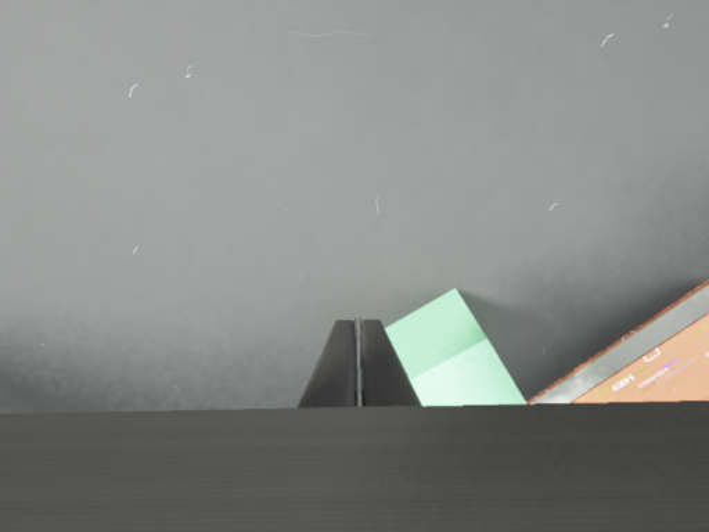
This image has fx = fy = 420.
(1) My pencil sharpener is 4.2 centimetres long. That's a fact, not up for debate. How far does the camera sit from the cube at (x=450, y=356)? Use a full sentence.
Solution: The camera sees the cube at (x=450, y=356) at a depth of 17.6 centimetres.
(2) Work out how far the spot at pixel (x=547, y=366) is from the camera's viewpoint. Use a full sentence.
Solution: The camera depth at the spot at pixel (x=547, y=366) is 23.9 centimetres.
